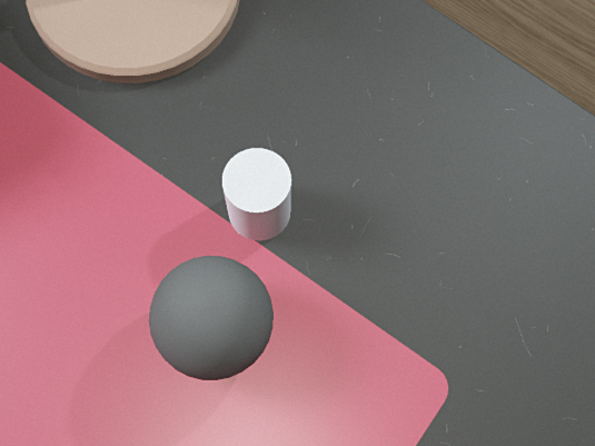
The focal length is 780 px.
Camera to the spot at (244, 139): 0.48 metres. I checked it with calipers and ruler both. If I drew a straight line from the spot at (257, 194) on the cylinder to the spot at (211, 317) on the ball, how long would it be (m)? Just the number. 0.074
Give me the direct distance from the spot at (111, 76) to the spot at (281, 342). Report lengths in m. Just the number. 0.194
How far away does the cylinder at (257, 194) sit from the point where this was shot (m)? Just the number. 0.415
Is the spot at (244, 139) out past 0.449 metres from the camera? yes
